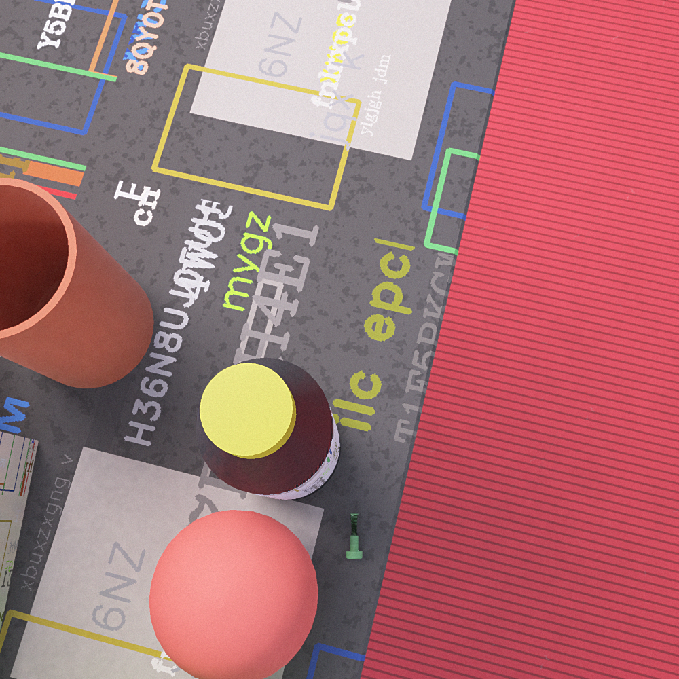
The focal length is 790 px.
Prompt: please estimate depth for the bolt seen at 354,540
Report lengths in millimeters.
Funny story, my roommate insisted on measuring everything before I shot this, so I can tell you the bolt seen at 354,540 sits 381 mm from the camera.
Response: 381

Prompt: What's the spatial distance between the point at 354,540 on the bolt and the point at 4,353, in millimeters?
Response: 180

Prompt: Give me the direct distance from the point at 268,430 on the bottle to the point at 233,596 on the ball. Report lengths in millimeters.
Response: 93

